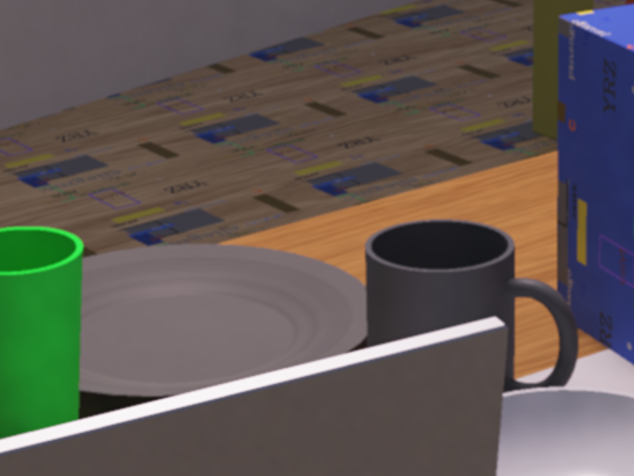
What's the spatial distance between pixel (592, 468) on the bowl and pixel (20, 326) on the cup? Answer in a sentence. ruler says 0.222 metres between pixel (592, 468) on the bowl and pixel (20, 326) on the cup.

As the crow flies, pixel (592, 468) on the bowl to pixel (20, 326) on the cup is 0.222 metres.

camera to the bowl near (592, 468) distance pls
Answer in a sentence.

The bowl near (592, 468) has a depth from the camera of 0.927 metres.

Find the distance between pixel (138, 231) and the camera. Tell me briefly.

The camera sees pixel (138, 231) at a depth of 3.107 metres.

